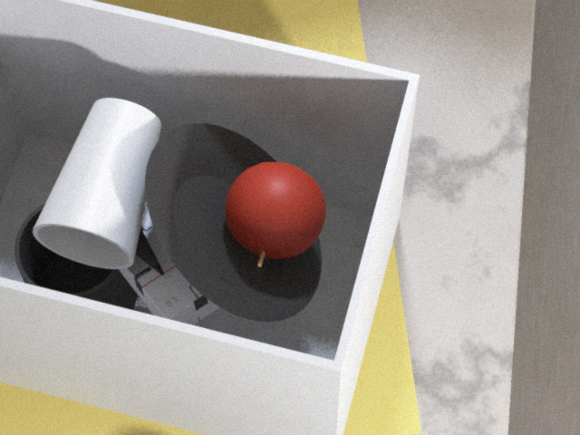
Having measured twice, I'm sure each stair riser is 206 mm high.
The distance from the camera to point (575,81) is 2255 mm.
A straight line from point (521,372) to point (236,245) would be 1155 mm long.
